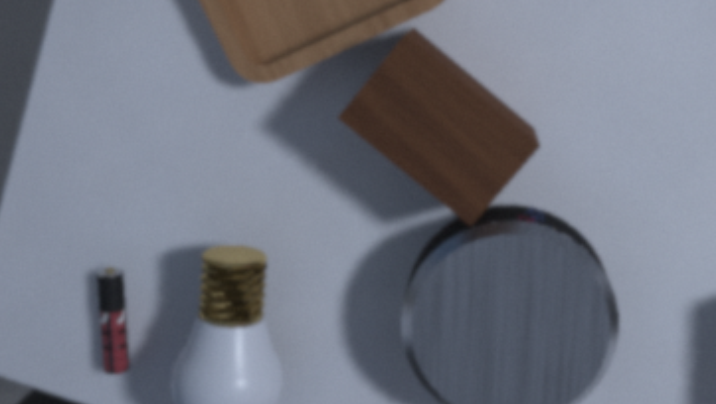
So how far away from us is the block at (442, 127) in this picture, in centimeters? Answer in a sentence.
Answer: It's 33.6 cm away.
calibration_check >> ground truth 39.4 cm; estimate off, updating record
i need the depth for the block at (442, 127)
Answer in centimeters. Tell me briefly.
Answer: Depth: 39.4 cm.
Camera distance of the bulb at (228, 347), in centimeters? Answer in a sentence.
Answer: The camera is 43.6 cm from the bulb at (228, 347).
